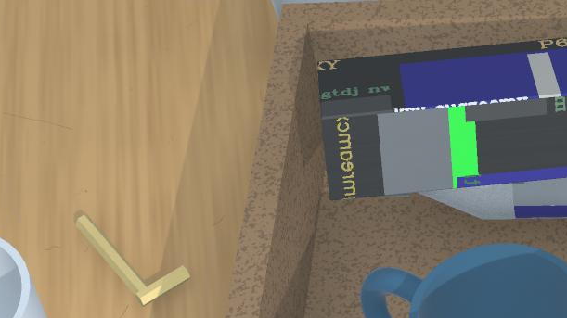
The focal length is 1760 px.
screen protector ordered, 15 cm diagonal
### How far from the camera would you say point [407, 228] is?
Roughly 77.4 cm from the viewpoint.

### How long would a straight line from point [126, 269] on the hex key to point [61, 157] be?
~8.9 cm

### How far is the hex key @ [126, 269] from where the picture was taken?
It's about 77.9 cm away.

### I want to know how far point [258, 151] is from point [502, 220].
approx 12.1 cm

